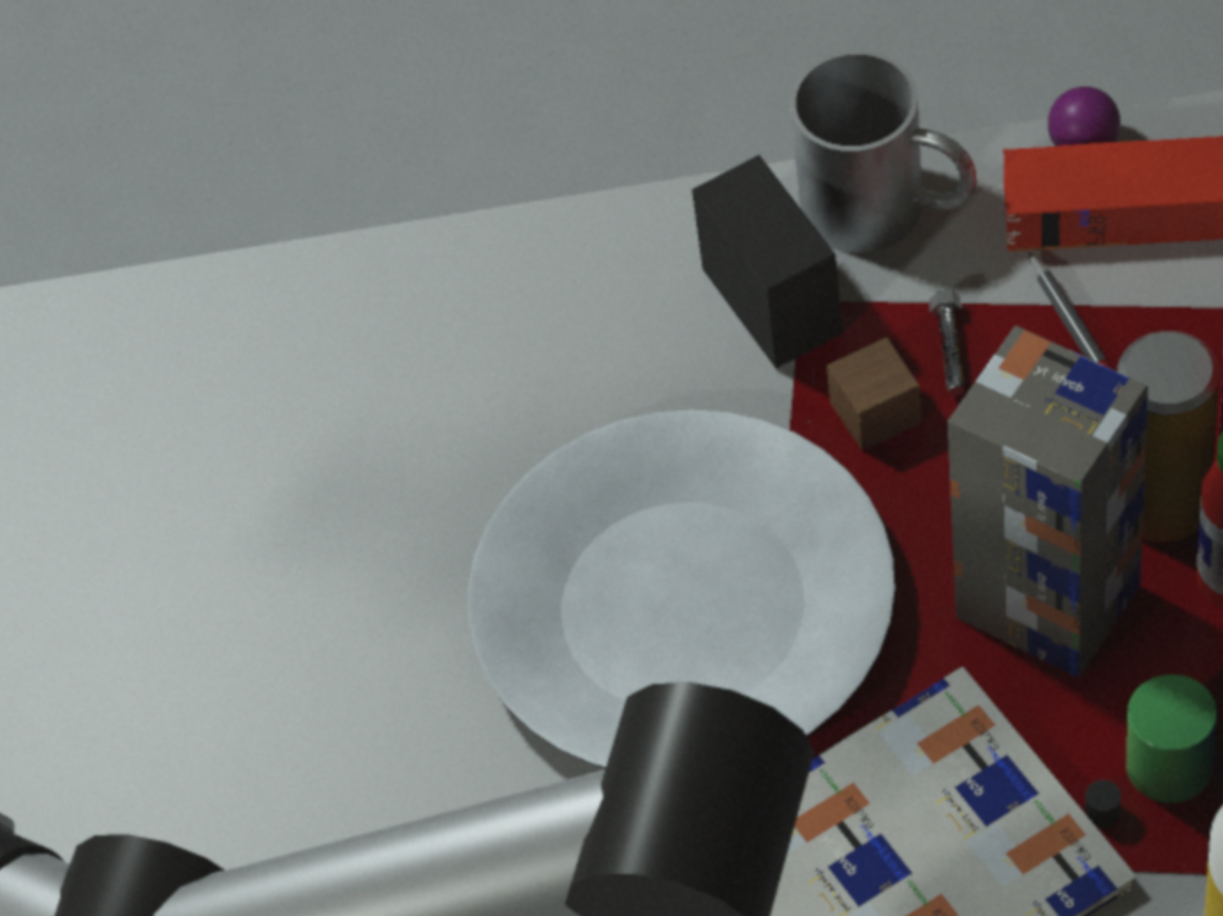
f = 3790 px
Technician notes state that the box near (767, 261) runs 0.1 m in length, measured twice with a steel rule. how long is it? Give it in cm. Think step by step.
True size = 10.0 cm (from the question)
There's nothing to calculate: the length is 10.0 cm.
